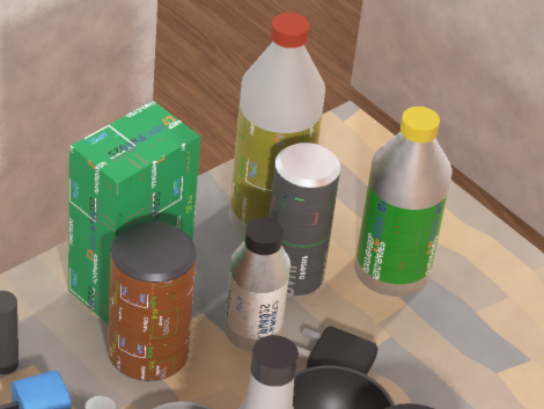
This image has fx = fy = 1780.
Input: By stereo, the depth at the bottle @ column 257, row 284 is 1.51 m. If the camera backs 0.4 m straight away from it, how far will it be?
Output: Going by the figure you gave, it's 1.91 m.
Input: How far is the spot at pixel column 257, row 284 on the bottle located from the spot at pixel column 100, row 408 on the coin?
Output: The 3D distance between the spot at pixel column 257, row 284 on the bottle and the spot at pixel column 100, row 408 on the coin comes to 0.17 m.
